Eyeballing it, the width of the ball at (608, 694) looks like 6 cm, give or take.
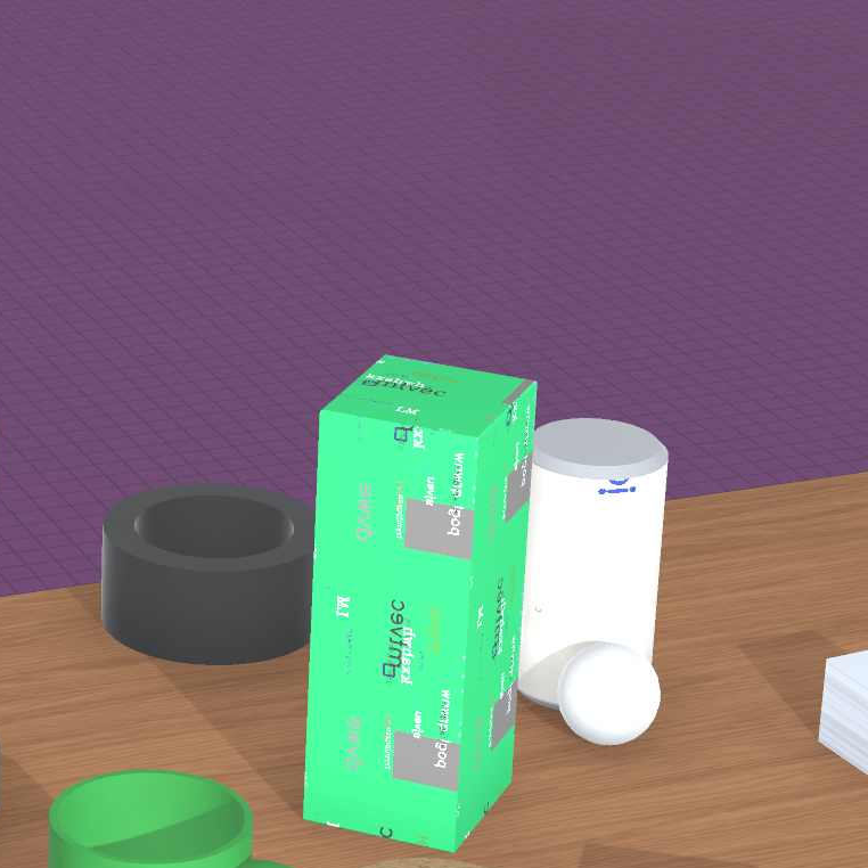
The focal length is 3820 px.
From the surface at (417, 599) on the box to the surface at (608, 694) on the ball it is 15 cm.
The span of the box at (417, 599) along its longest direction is 20 cm.
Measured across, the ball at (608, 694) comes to 5 cm.
